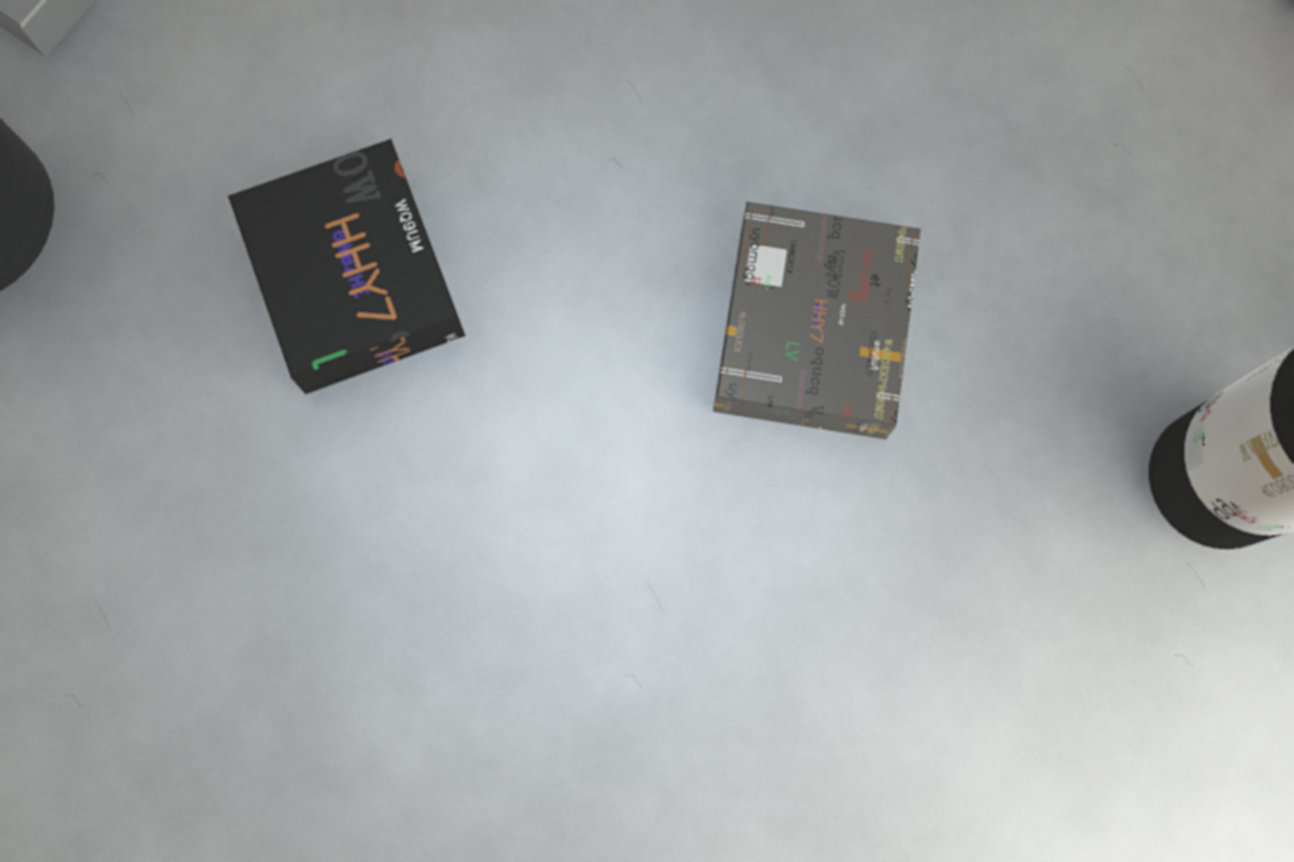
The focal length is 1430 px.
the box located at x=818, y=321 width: 7 cm
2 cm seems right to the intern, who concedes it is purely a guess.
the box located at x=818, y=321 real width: 7 cm
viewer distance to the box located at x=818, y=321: 58 cm
